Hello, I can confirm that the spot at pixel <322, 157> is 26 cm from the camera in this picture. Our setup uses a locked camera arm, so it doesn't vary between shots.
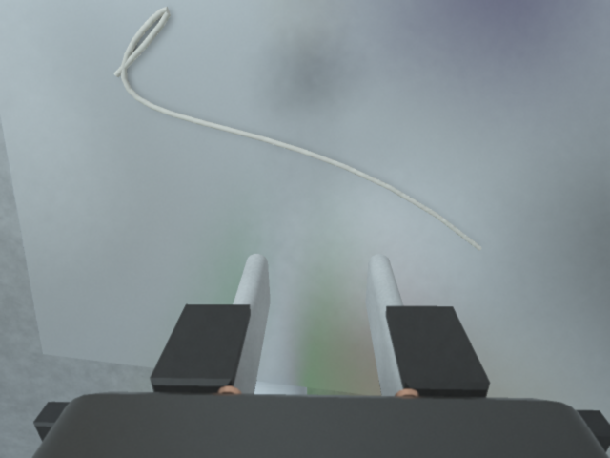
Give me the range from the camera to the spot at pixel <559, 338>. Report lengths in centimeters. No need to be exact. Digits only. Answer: 34
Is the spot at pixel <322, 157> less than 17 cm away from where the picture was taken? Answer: nope
